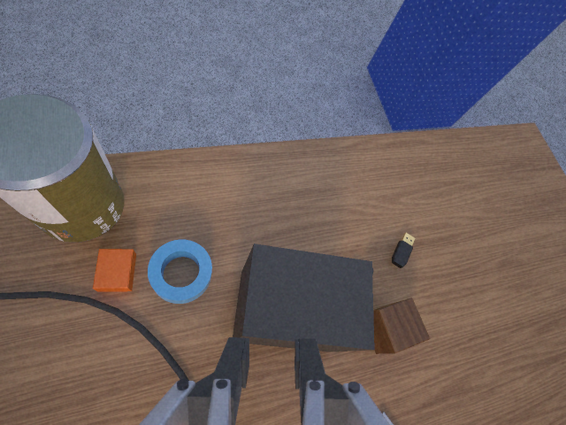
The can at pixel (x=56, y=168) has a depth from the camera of 8.2 in.
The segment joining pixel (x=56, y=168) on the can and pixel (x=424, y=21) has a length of 55.4 in.
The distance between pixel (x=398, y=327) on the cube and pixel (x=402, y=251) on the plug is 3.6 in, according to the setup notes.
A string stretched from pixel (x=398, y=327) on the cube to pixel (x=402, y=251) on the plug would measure 3.6 in.
